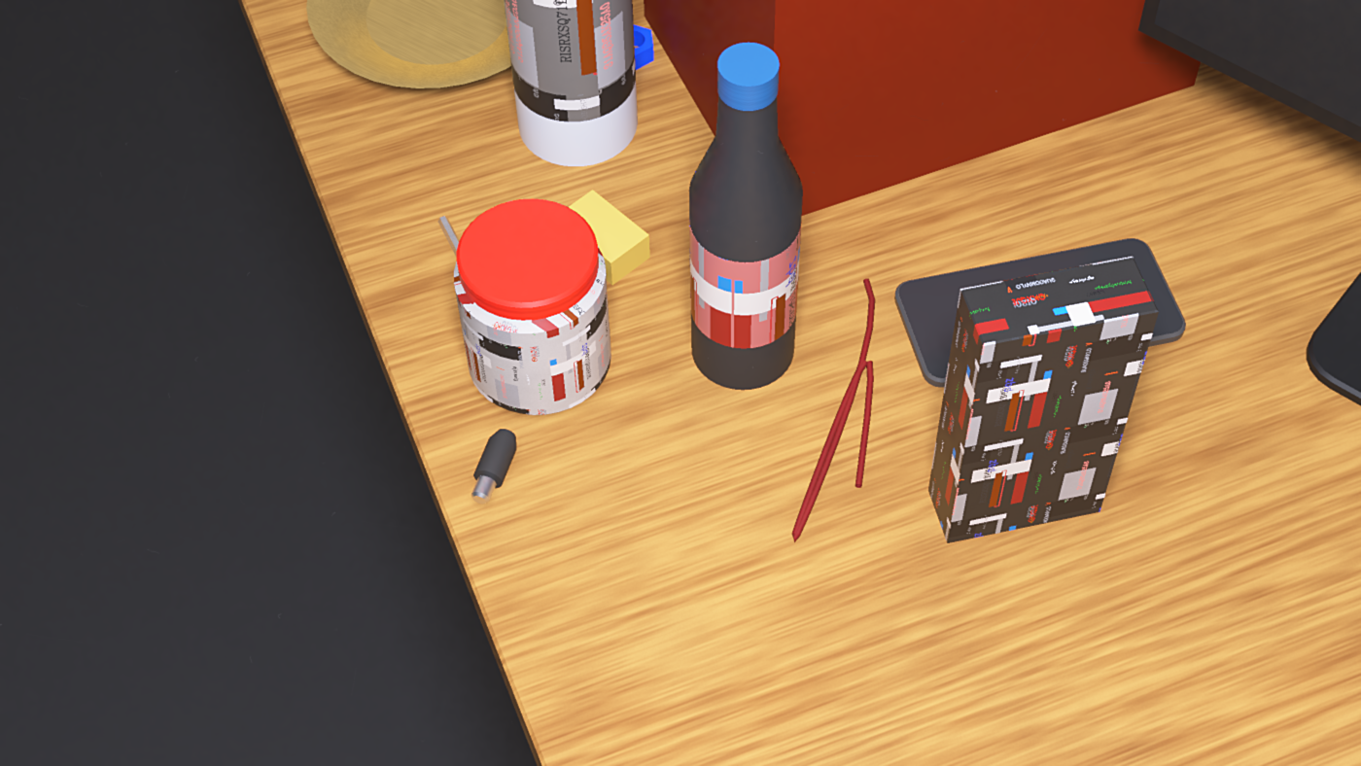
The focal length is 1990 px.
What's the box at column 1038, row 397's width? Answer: 9.5 centimeters.
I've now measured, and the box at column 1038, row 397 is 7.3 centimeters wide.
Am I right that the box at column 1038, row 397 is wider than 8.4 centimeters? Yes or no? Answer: No.
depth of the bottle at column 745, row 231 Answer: 78.8 centimeters.
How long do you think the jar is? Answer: 9.3 centimeters.
